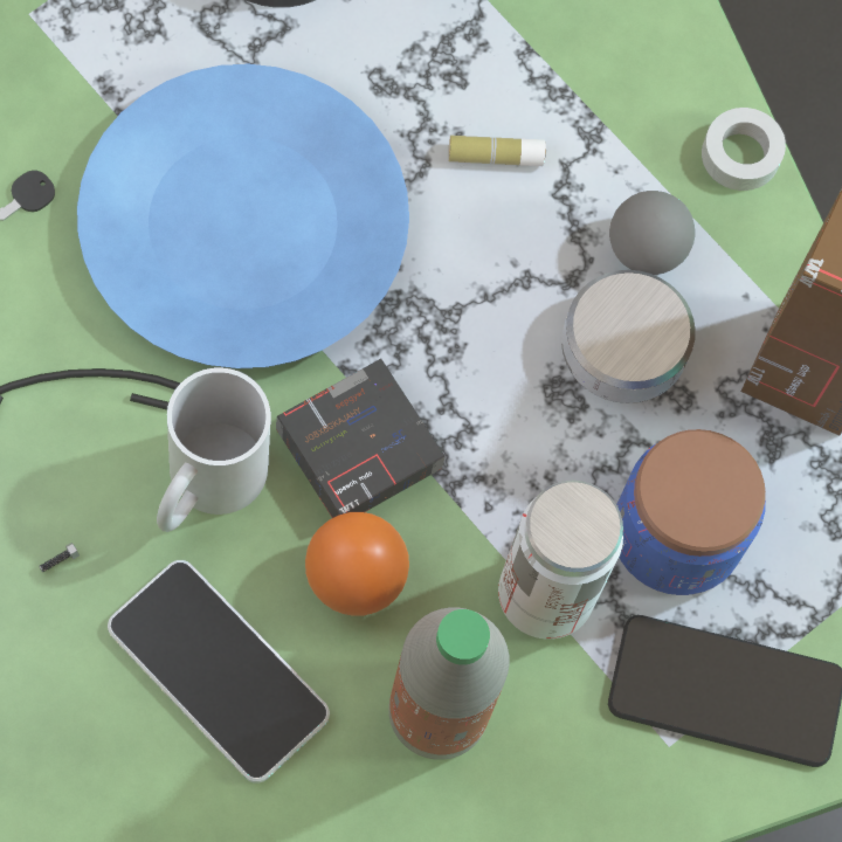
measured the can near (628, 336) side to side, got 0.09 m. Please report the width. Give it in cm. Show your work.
Actual size ≈ 9.0 cm, as given
So the width is 9.0 cm.
